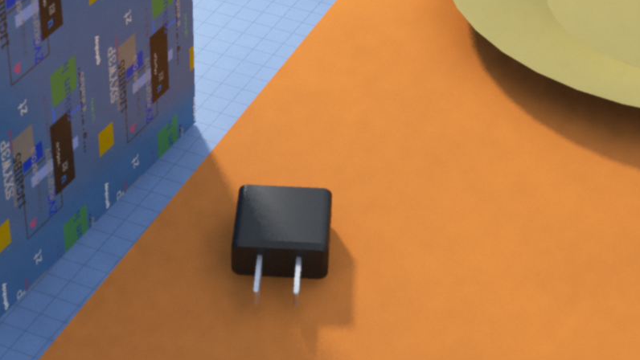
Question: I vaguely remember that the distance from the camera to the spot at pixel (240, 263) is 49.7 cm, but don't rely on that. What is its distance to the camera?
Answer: Roughly 53.9 cm.

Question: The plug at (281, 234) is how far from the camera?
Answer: Roughly 53.7 cm.

